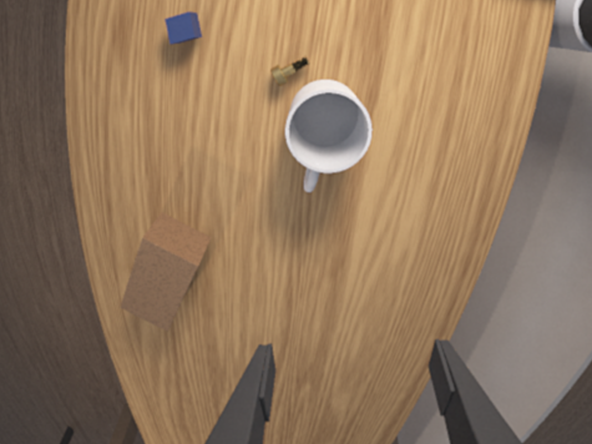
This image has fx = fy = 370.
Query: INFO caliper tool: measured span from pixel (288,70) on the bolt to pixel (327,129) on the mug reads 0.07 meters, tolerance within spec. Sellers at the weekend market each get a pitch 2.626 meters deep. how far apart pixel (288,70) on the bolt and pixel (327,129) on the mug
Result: 0.07 meters
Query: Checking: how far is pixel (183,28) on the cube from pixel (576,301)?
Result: 0.592 meters
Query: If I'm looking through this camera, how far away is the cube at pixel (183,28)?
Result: 0.287 meters
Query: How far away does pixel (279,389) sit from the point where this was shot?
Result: 0.549 meters
